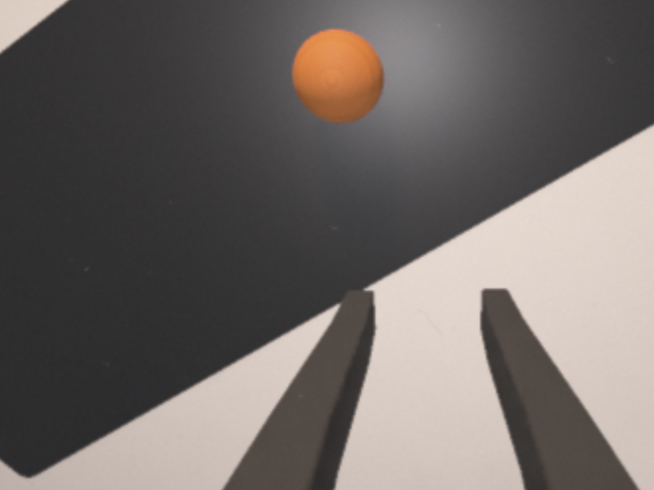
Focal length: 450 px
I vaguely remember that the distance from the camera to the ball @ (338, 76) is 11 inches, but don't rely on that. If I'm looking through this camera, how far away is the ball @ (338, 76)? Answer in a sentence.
The ball @ (338, 76) sits about 7.6 inches away.
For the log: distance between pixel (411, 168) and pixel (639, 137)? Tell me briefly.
5.1 inches
